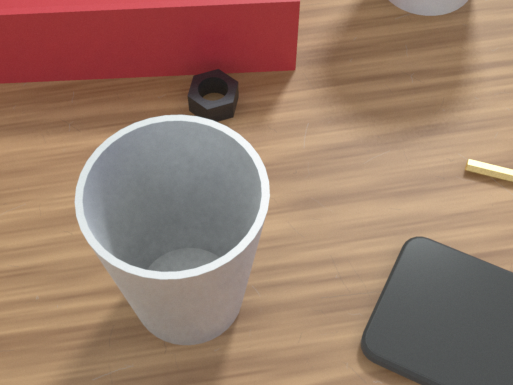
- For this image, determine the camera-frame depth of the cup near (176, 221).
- The depth at the cup near (176, 221) is 37.7 cm.
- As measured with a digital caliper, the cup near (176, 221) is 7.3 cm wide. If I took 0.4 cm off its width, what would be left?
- Going by the figure you gave, it's 6.9 cm.
